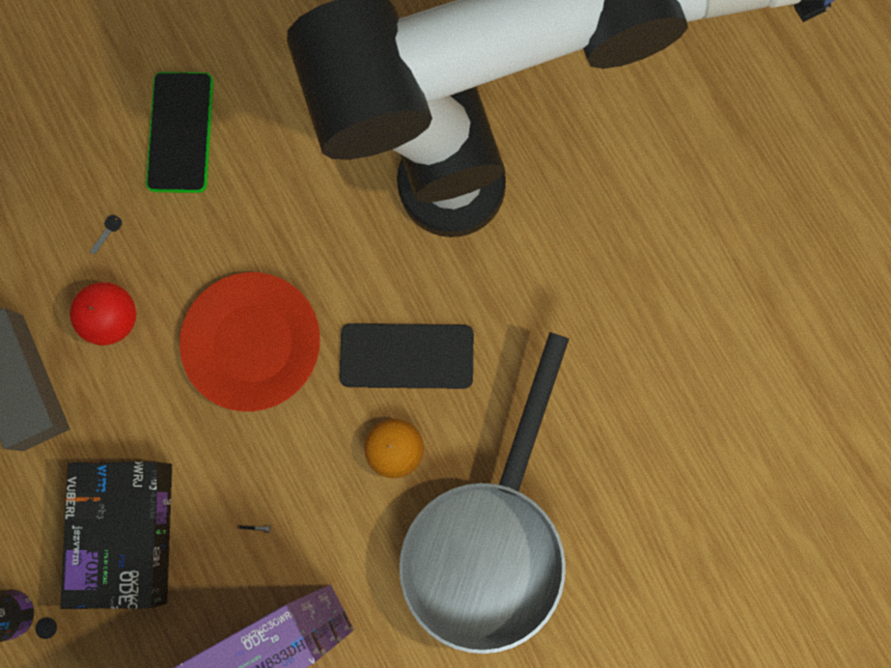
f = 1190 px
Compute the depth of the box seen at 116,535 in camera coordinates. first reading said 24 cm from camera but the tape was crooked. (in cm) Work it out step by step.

Real span ≈ 15.1 cm
Edge pixels: (113, 608), (119, 462)
Span in the image = √((119 - 113)² + (608 - 462)²) = 146 px
Distance = focal length · real span / span in the image = 1190 · 15.1 / 146 = 123.1 cm
